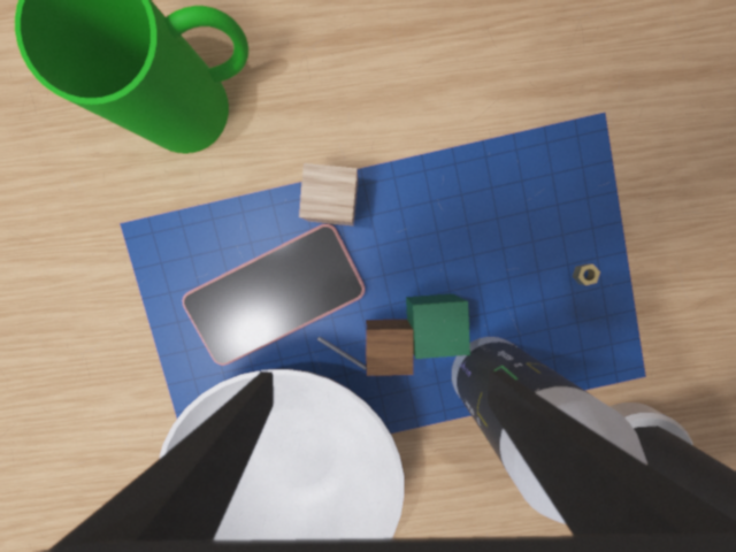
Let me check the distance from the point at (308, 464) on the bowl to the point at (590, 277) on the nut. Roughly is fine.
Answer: 29 cm
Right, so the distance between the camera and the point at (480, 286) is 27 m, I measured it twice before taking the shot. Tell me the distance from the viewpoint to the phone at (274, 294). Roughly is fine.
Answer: 26 cm
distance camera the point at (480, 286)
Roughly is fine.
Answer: It looks closer to 27 cm, so I'd double-check that 27 m.
